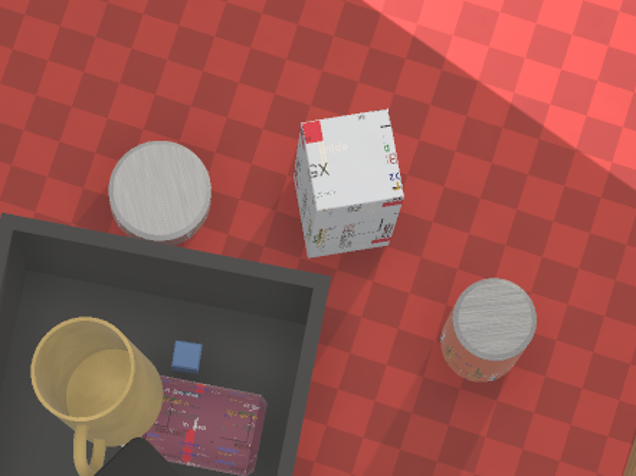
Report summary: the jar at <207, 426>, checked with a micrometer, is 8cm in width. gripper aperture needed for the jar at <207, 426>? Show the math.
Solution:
True size = 8.0 cm (as stated)
So the width is 8.0 cm.
